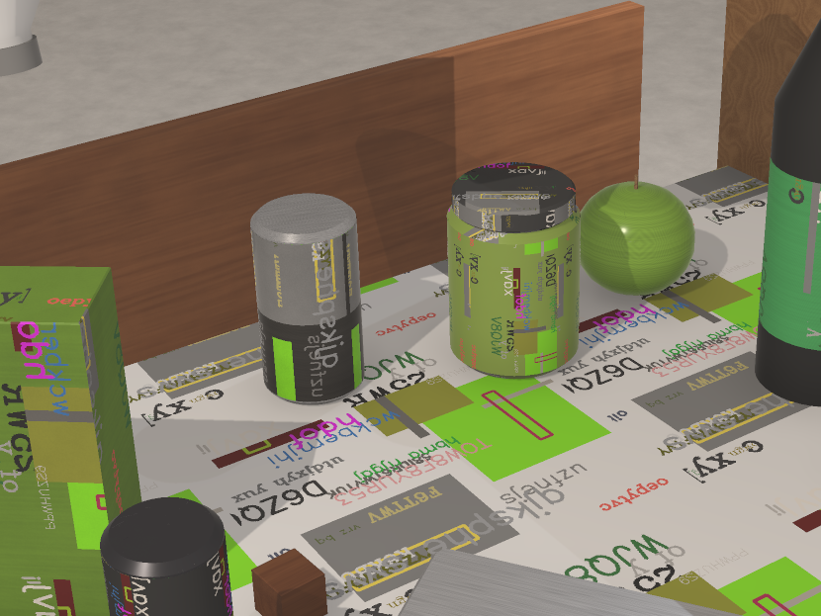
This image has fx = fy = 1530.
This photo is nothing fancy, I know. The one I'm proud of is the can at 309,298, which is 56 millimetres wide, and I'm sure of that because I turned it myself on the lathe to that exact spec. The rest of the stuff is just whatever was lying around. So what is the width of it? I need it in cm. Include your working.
Real span = 5.6 cm (from the question)
Answer: 5.6 cm
